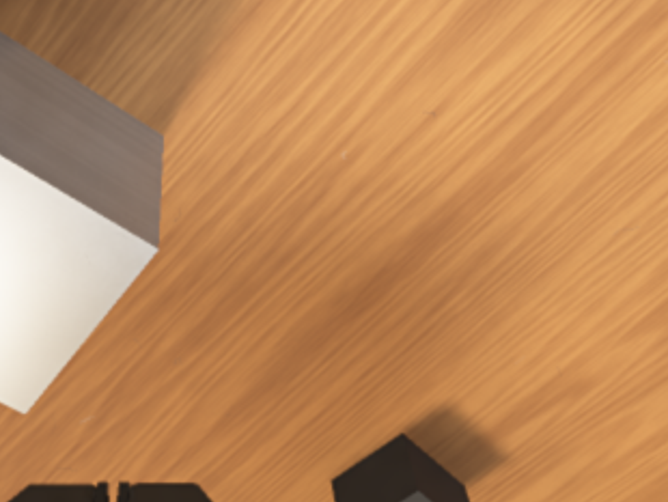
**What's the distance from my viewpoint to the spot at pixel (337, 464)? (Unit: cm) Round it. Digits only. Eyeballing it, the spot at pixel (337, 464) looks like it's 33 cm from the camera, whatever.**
24

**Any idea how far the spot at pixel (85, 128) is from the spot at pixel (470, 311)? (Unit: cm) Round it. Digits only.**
10

